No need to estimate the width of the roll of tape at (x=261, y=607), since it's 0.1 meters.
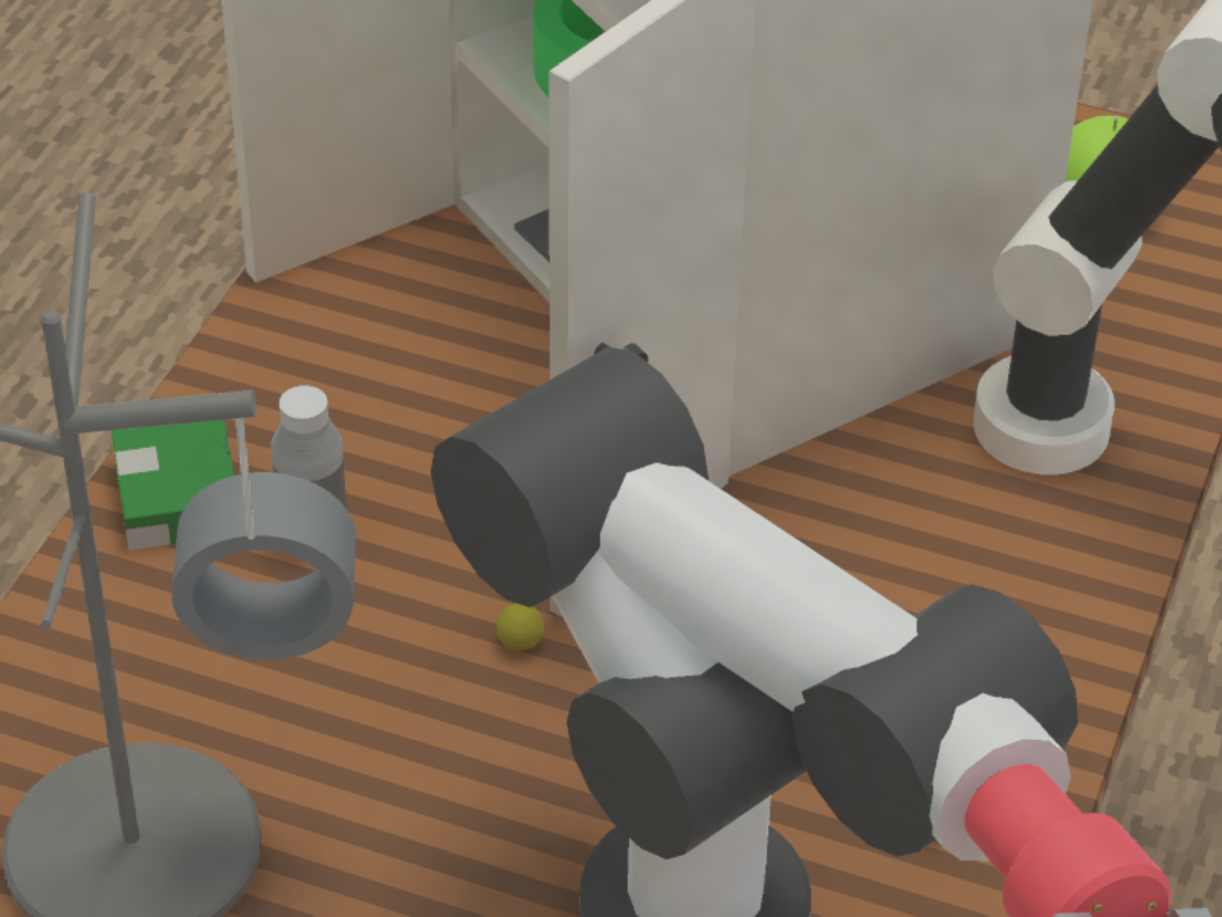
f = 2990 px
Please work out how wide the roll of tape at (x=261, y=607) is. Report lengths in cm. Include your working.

Real span = 10.0 cm (your figure)
So the width is 10.0 cm.
